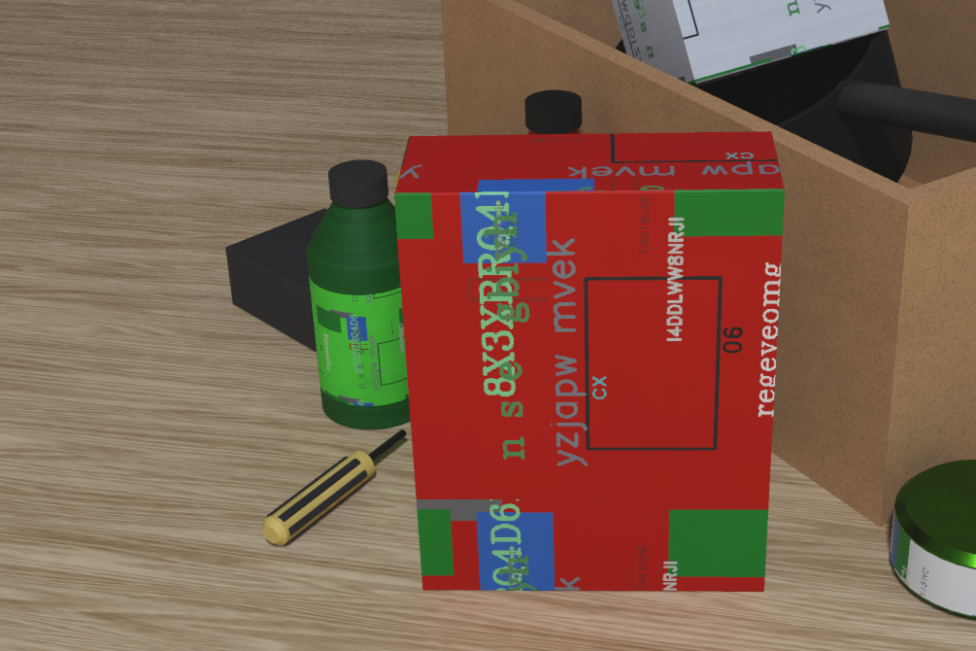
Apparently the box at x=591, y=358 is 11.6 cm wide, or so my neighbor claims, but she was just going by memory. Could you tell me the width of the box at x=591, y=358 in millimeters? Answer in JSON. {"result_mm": 156}
